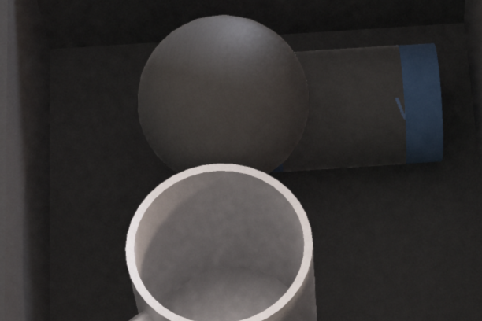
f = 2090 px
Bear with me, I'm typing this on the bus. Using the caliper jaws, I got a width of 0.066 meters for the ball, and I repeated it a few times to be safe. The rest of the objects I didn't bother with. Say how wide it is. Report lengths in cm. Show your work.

Actual size ≈ 6.6 cm (given)
There's nothing to calculate: the width is 6.6 cm.
